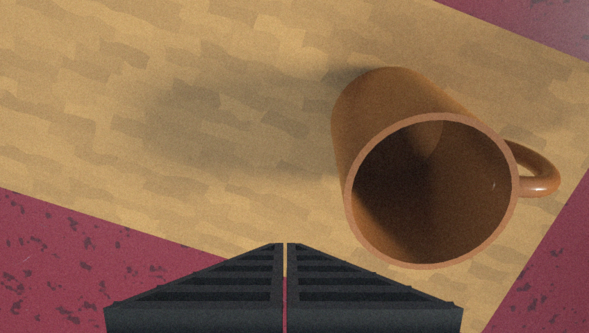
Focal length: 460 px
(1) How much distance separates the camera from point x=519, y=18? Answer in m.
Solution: 0.265 m.
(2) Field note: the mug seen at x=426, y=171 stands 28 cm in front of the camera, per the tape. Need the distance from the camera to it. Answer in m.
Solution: 0.28 m.
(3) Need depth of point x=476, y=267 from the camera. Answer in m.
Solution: 0.325 m.
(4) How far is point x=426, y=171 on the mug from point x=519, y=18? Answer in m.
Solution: 0.102 m.
